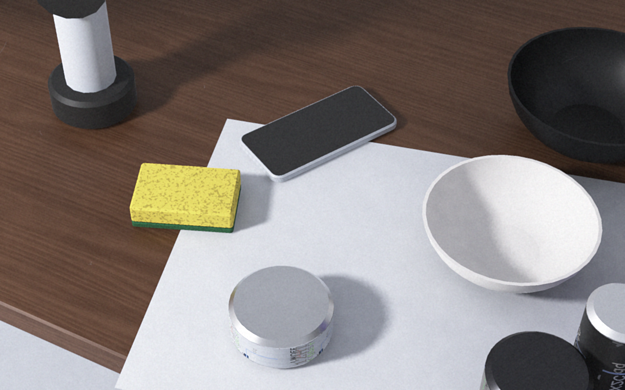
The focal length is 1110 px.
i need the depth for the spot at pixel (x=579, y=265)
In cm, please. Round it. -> Approx. 91 cm
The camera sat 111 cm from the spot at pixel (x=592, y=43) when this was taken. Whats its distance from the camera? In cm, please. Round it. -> 111 cm
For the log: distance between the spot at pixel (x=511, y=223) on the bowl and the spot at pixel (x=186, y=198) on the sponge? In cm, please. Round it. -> Approx. 29 cm
